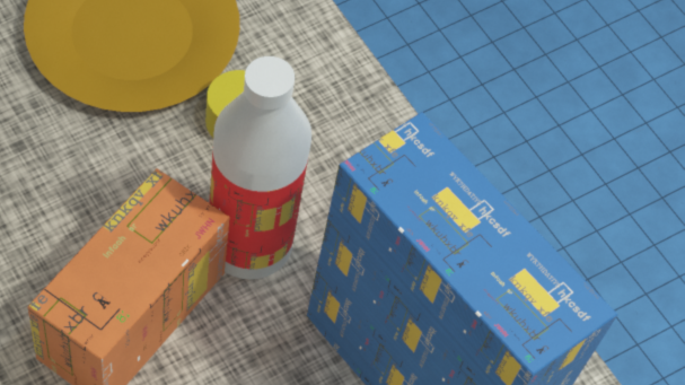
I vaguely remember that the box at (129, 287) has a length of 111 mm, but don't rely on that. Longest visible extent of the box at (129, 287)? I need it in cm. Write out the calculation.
Distance from the camera ≈ 97.7 cm
Edge pixels: (54, 371), (205, 200)
Size in the image = √((205 − 54)² + (371 − 200)²) = 228 px
Focal length ≈ 1440 px
Physical size = distance from the camera × size in the image ÷ focal length = 97.7 × 228 ÷ 1440 = 15.5 cm
